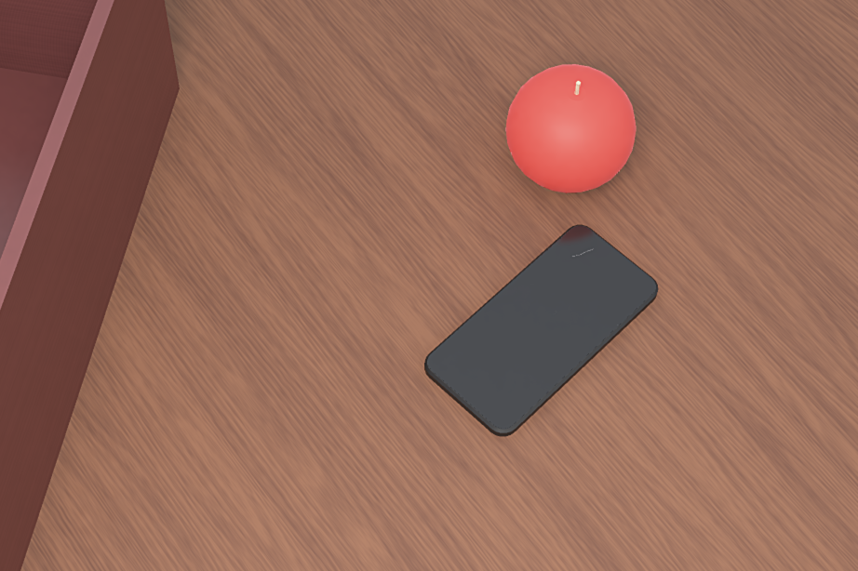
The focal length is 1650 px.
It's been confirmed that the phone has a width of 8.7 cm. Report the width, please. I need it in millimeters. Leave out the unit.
87
